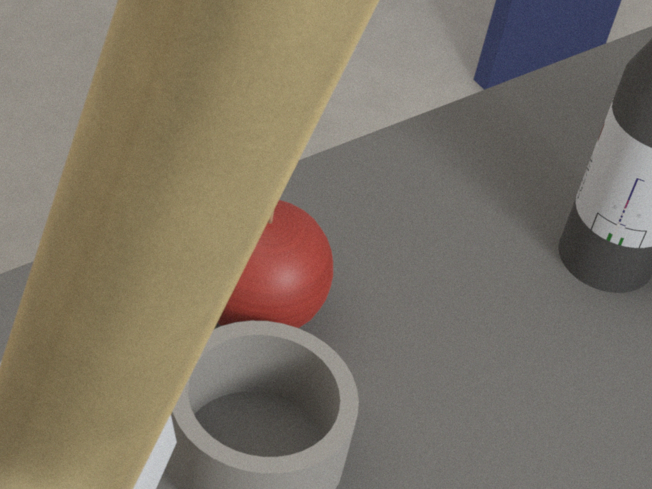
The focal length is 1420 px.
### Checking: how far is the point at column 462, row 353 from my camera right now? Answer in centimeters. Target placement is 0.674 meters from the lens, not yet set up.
~80.5 cm

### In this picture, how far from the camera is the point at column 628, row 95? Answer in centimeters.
~77 cm

